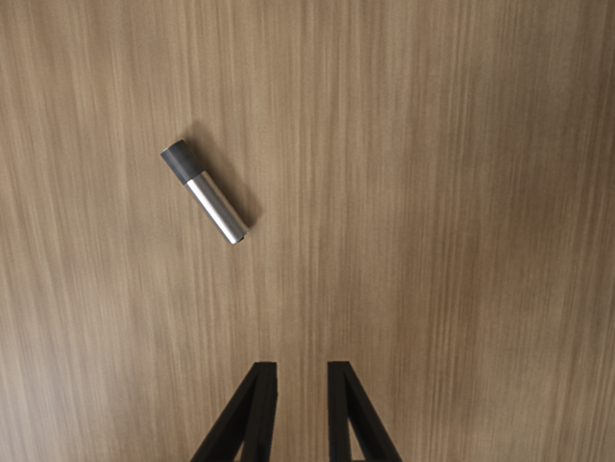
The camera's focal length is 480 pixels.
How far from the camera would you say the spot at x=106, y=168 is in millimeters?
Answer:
194
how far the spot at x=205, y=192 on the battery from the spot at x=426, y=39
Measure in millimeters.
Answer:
101
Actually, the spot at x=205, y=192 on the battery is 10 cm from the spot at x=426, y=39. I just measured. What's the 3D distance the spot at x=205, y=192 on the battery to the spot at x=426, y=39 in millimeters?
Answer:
100
